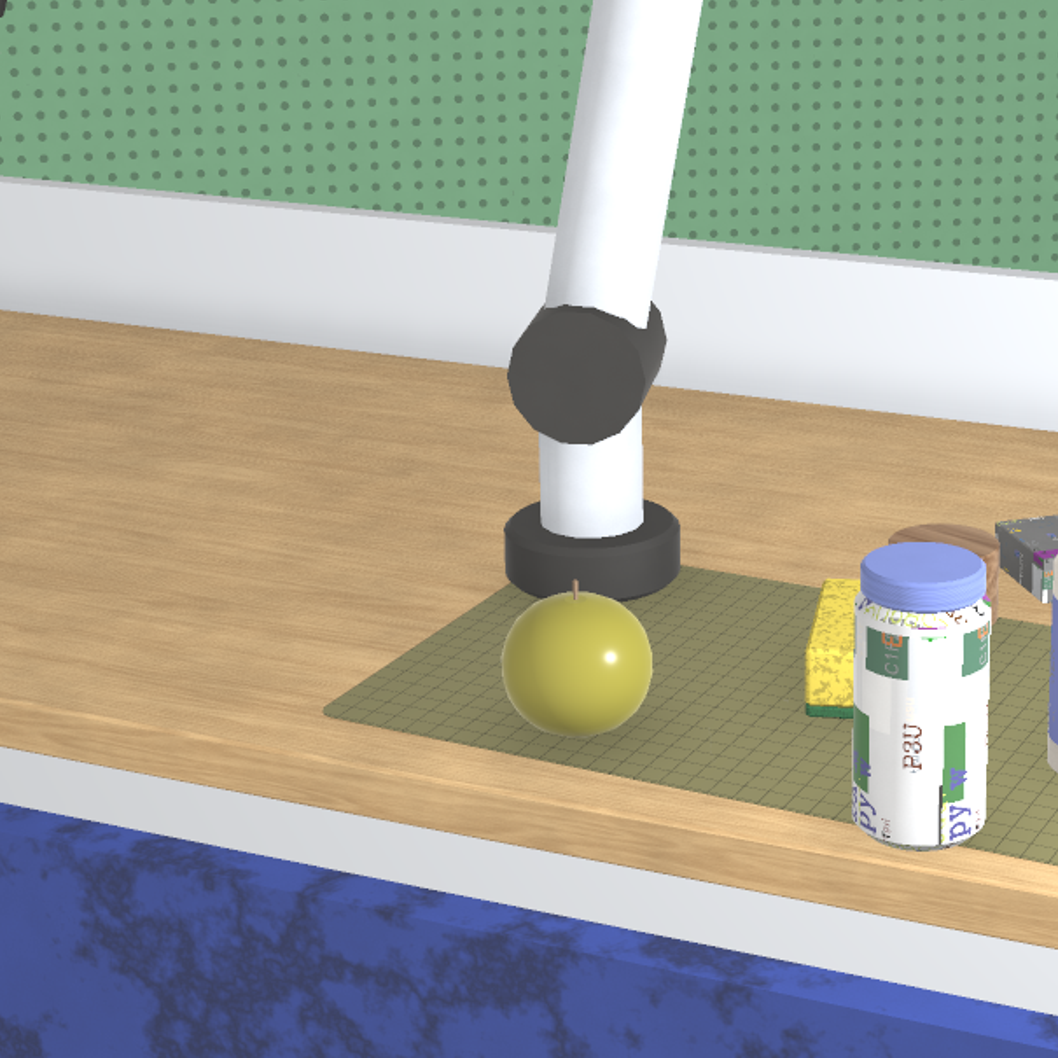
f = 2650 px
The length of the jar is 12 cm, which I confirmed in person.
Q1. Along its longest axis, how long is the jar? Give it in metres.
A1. 0.12

